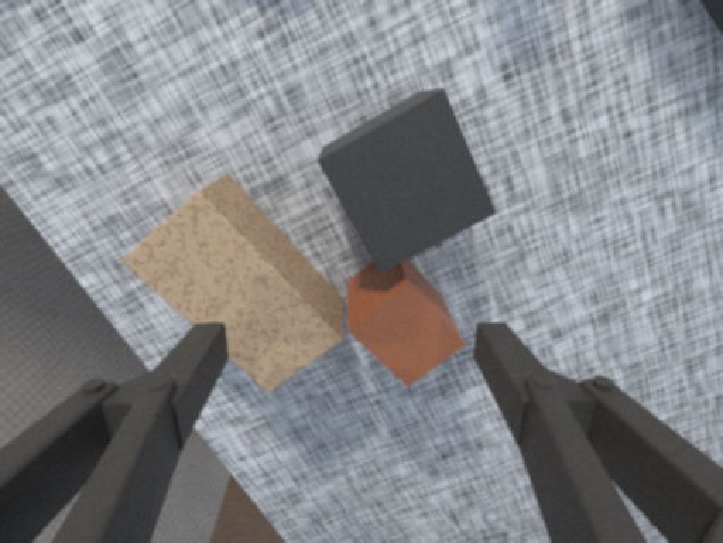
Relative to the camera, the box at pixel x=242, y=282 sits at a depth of 0.189 metres.
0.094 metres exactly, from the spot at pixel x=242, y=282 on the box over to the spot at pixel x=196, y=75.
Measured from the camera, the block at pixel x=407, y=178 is 0.154 metres away.
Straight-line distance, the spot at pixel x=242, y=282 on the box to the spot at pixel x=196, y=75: 0.094 metres.
